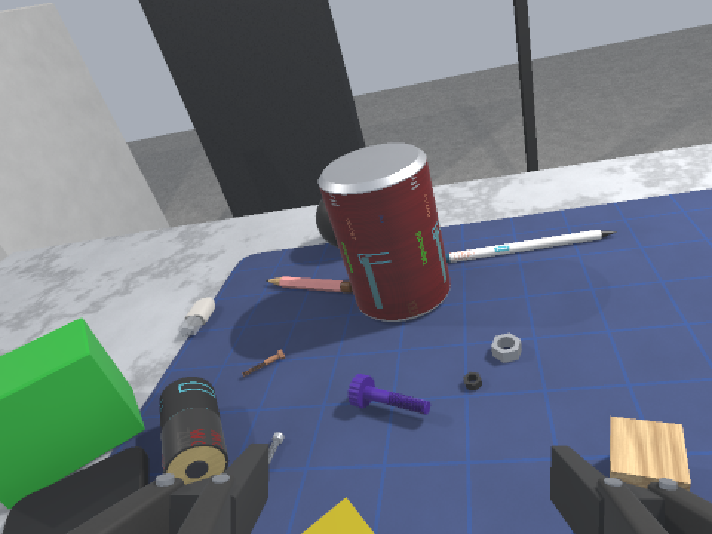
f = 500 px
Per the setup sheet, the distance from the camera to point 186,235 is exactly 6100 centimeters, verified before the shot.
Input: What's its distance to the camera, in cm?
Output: I think there's been a mix-up: it looks like 60.2 centimeters, not 6100 centimeters.
